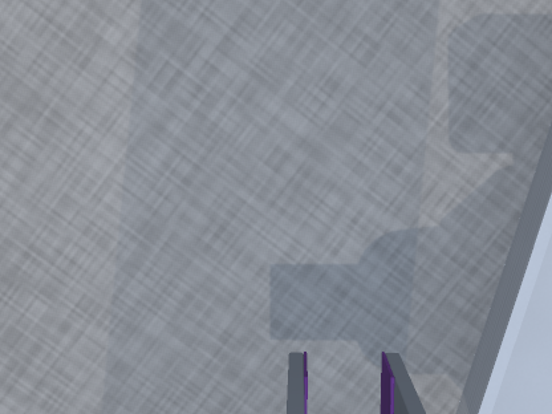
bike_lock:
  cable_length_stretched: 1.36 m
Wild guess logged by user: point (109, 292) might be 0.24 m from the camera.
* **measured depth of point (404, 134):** 0.21 m
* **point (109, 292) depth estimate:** 0.22 m
